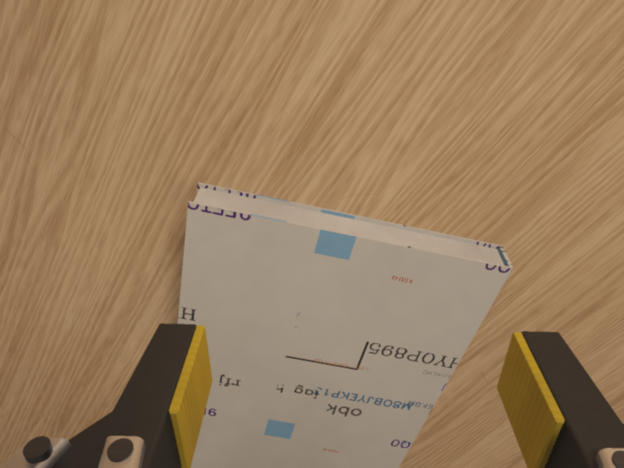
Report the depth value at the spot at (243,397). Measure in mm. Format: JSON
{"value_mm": 295}

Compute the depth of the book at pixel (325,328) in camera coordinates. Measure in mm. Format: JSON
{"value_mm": 260}

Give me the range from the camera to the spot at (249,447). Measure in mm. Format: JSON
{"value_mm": 323}

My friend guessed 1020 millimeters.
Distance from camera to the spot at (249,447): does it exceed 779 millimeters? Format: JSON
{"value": false}

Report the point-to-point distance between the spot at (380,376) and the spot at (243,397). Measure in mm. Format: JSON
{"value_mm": 83}

